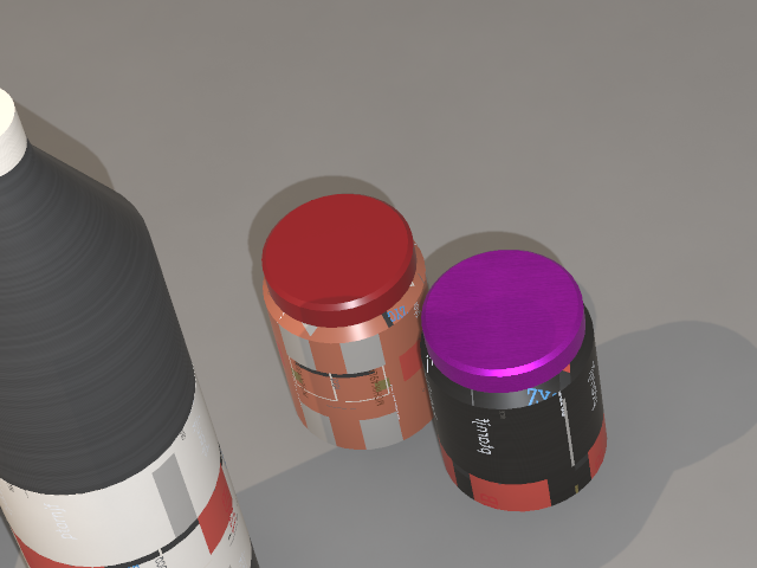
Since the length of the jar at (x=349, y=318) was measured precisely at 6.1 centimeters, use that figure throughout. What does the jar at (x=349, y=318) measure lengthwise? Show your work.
True size ≈ 6.1 cm (your figure)
So the length is 6.1 cm.
